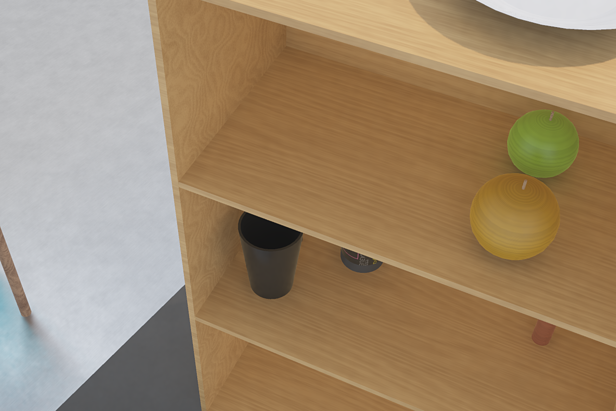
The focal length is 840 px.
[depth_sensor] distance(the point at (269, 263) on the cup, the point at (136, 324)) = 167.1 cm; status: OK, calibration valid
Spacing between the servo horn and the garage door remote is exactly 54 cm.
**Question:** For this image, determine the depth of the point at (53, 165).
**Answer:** 319.8 cm

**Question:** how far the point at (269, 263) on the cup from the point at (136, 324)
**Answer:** 167.1 cm

